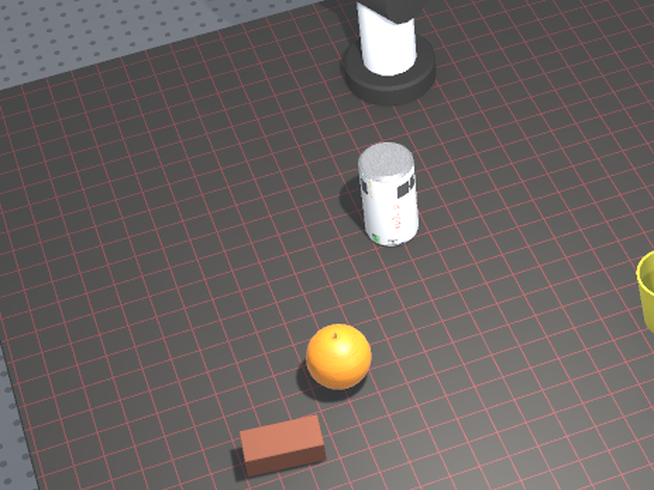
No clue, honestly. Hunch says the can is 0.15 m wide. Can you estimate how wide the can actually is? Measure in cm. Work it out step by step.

Distance from the camera ≈ 217.7 cm
Endpoints: (362, 196), (414, 192)
Apparent span = sqrt((414 - 362)^2 + (196 - 192)^2) = 52 px
Focal length ≈ 1820 px
Physical span = distance from the camera * apparent span / focal length = 217.7 * 52 / 1820 = 6.2 cm
